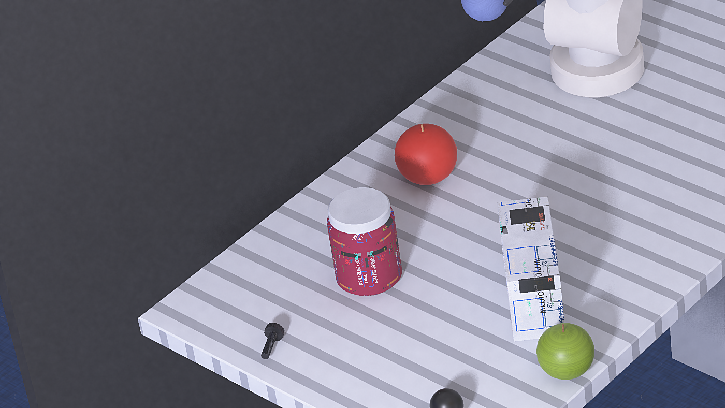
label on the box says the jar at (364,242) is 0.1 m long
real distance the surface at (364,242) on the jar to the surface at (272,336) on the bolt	0.12 m.
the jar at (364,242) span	0.1 m.
